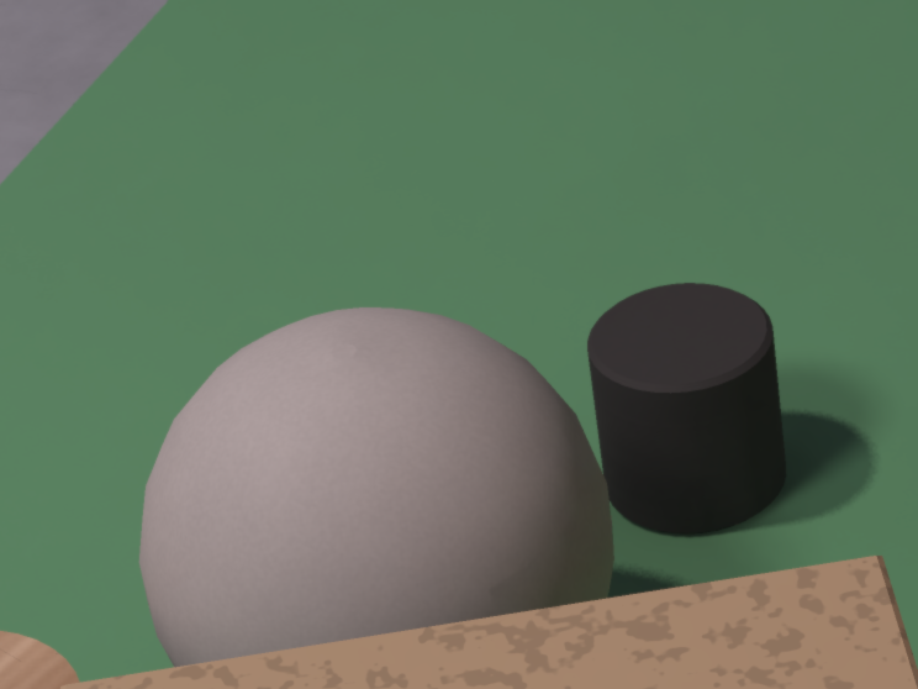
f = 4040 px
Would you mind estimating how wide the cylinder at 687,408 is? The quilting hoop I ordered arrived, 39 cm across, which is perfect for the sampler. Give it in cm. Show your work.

Depth: about 60.9 cm
Edge pixels: (596, 417), (779, 399)
Apparent span = sqrt((779 - 596)^2 + (417 - 399)^2) = 184 px
Physical span = depth * apparent span / focal length = 60.9 * 184 / 4040 = 2.8 cm
